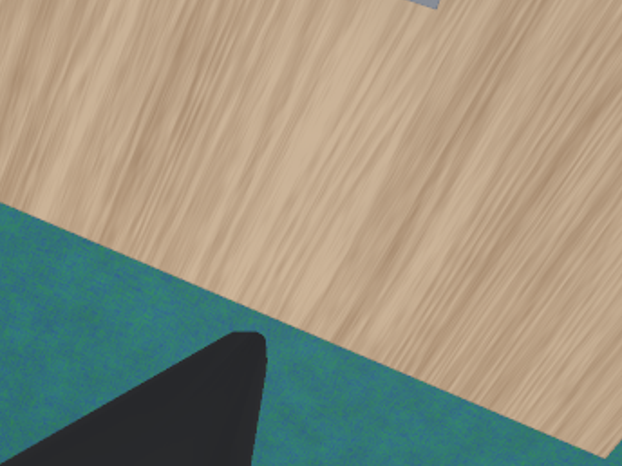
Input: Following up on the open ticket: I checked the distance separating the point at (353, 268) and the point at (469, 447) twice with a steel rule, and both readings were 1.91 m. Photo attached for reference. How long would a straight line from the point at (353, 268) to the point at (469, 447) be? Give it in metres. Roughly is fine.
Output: 1.91
